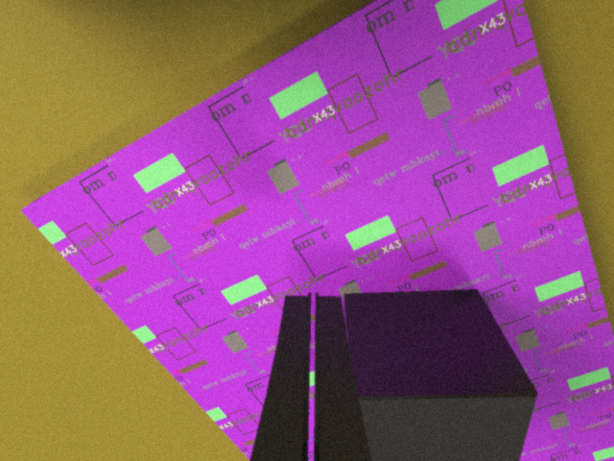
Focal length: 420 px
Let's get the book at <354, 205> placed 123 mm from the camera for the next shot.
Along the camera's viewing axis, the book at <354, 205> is 136 mm out.
